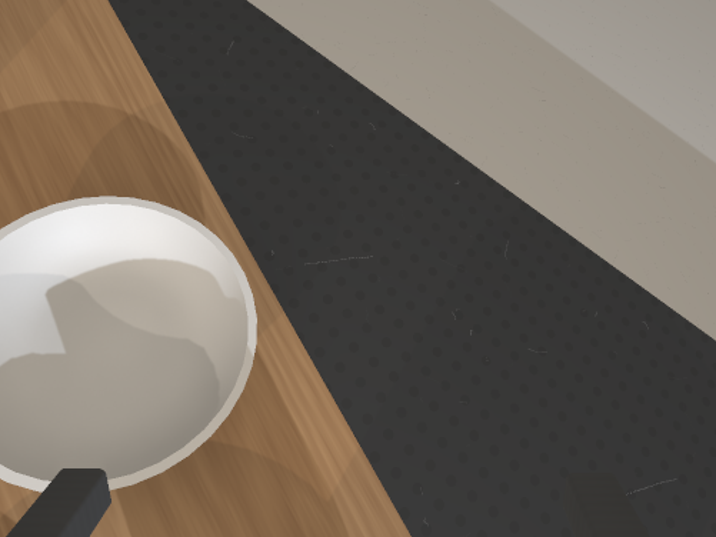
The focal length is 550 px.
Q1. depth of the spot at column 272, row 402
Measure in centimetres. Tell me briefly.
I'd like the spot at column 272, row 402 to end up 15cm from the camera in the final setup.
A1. The distance between the lens and the spot at column 272, row 402 is 20.4cm.

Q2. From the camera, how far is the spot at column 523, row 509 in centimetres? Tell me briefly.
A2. The depth of the spot at column 523, row 509 is 21.4cm.

